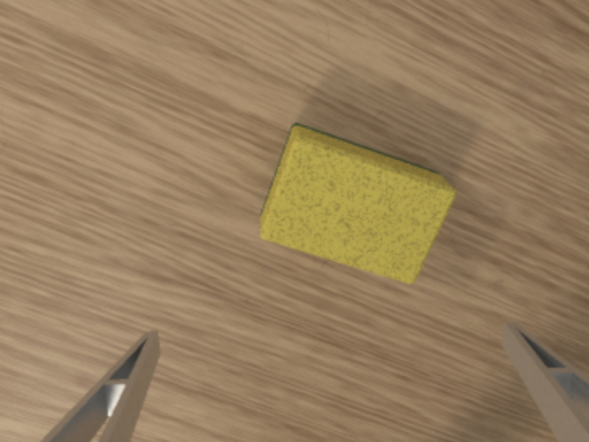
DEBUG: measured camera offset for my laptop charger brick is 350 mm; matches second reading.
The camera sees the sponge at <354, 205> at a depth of 277 mm.
